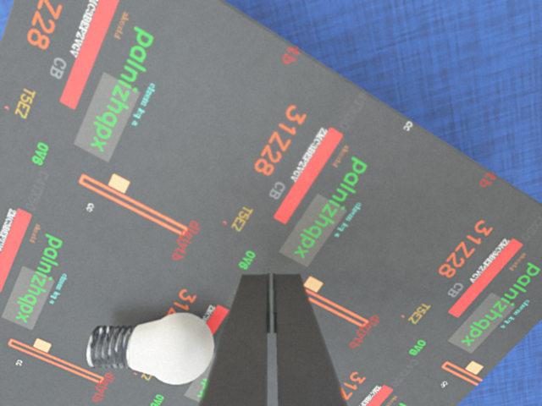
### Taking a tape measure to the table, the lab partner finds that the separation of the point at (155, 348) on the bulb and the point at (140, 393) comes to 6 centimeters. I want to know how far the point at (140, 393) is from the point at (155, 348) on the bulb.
6 centimeters

